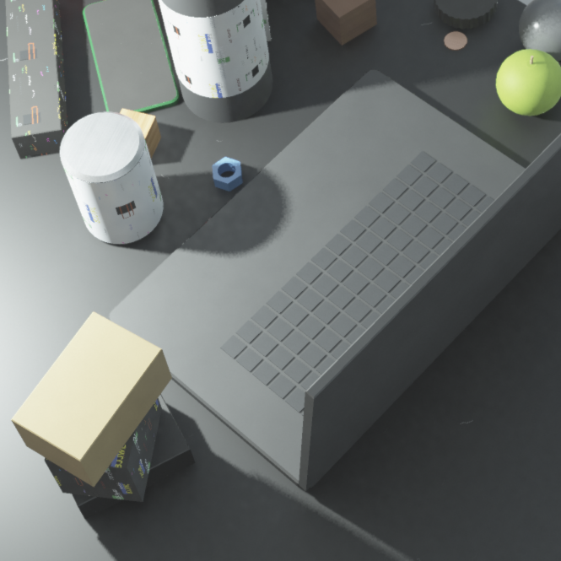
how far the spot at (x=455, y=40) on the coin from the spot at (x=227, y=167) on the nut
25.5cm

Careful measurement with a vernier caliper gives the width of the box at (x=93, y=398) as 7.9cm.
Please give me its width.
7.9cm

